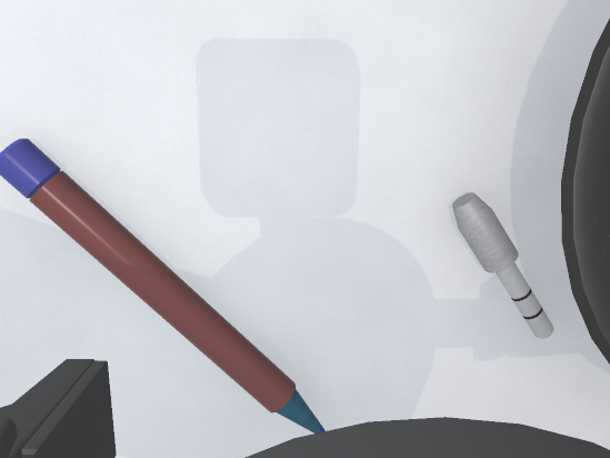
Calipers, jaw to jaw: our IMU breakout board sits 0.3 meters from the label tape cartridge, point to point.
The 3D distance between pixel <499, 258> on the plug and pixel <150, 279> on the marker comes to 0.1 meters.
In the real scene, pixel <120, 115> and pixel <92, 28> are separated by 0.02 meters, point to point.
